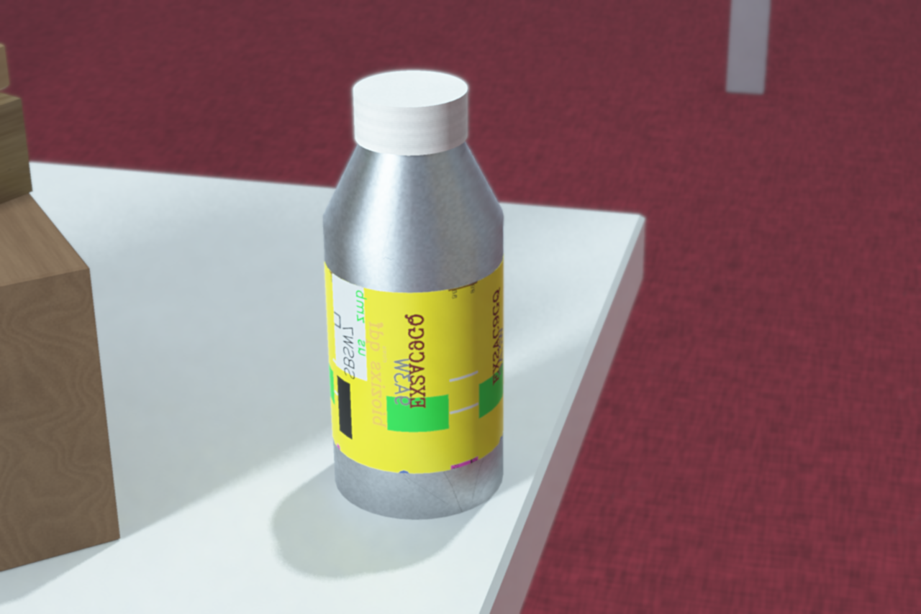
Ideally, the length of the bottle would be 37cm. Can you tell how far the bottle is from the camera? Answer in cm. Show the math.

Physical span ≈ 12.3 cm
Edge pixels: (410, 70), (418, 519)
Apparent span = sqrt((418 - 410)^2 + (519 - 70)^2) = 449 px
Focal length ≈ 1710 px
Distance = focal length * physical span / apparent span = 1710 * 12.3 / 449 = 46.8 cm
